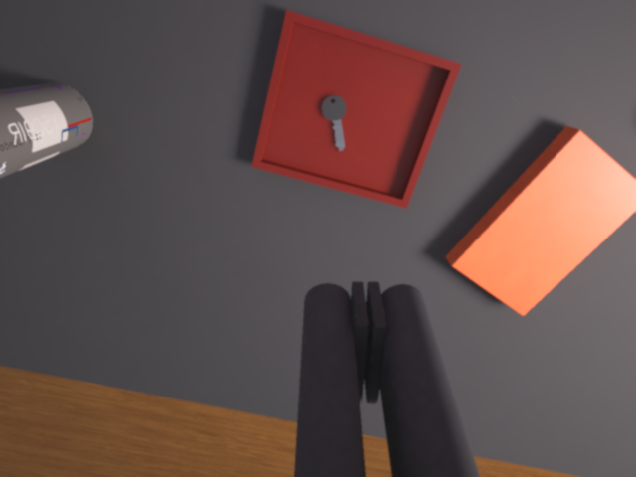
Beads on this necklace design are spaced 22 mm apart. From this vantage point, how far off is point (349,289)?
It's roughly 444 mm from the lens.
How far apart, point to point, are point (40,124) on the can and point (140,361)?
They're about 275 mm apart.
